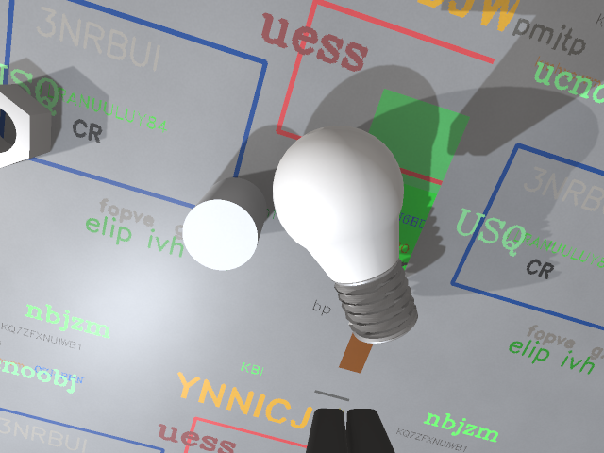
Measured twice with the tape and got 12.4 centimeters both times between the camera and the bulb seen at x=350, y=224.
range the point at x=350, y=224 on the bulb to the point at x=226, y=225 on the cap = 3.9 centimeters
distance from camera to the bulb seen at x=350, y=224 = 12.4 centimeters
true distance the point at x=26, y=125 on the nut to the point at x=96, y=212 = 3.8 centimeters
